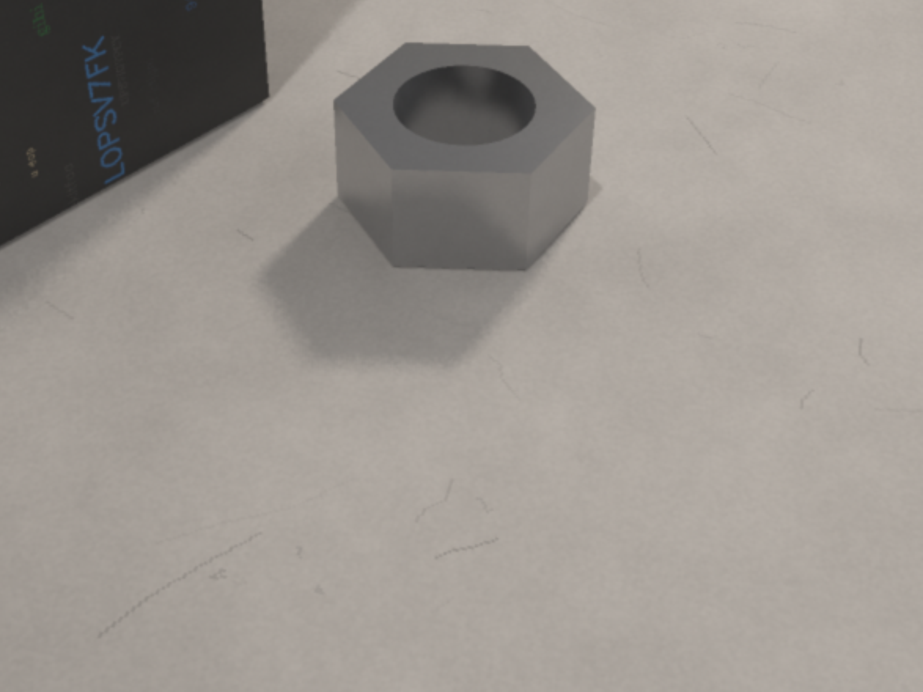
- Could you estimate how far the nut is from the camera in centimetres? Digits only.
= 19.4
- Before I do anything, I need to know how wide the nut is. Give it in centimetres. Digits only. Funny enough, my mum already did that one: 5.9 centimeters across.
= 5.9
